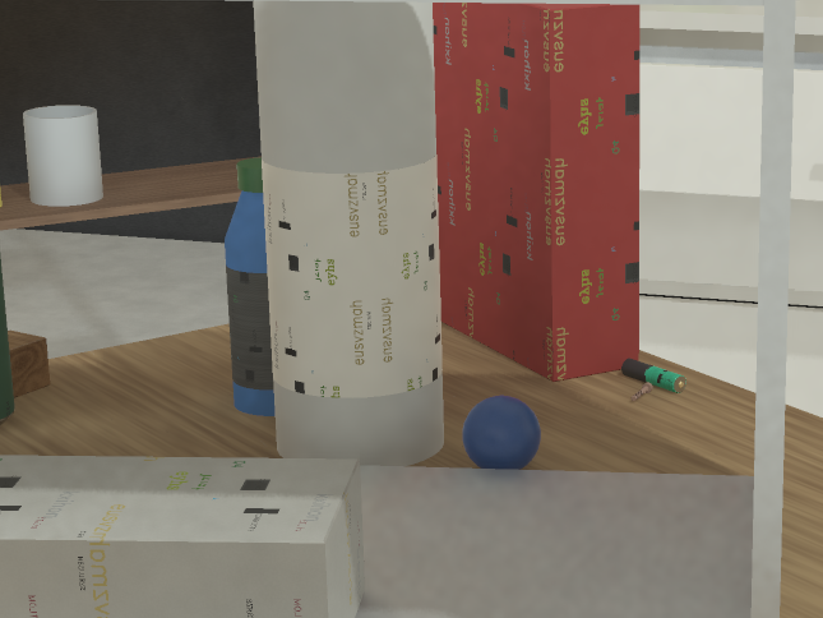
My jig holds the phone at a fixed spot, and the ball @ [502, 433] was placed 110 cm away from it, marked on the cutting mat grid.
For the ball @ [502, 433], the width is 4 cm.
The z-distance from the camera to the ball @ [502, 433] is 110 cm.
